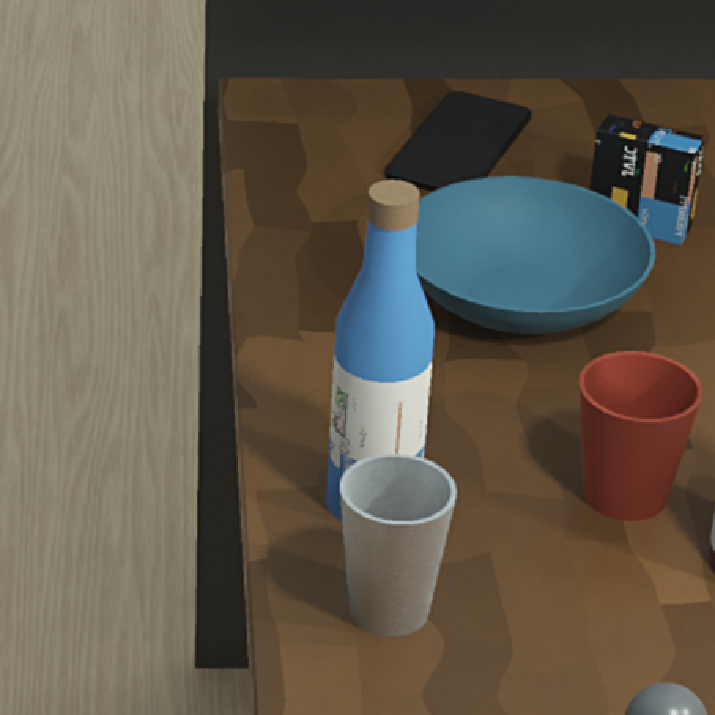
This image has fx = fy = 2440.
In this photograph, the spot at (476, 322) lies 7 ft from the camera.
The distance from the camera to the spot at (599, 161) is 8 ft.
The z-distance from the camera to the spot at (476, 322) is 7 ft.
